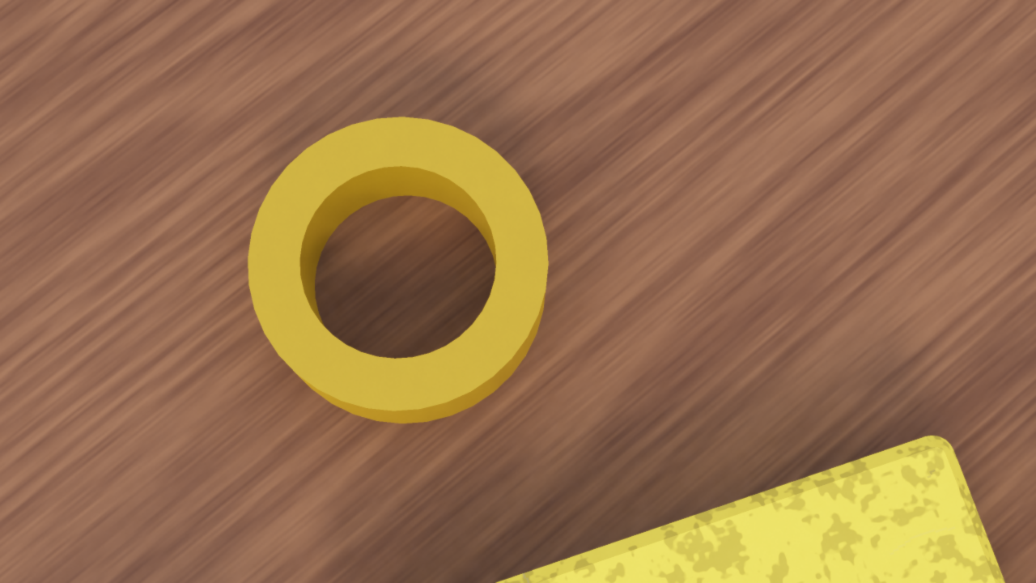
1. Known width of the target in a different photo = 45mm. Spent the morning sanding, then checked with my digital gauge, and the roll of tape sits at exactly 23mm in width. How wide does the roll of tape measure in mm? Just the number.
23
